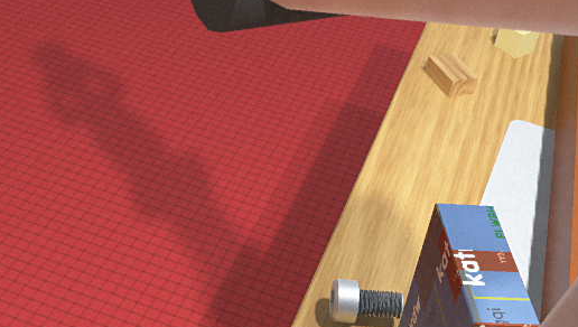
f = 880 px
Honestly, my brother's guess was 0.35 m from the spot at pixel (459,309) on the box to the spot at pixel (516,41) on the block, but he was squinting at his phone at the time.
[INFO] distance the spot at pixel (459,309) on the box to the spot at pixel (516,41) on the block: 0.596 m
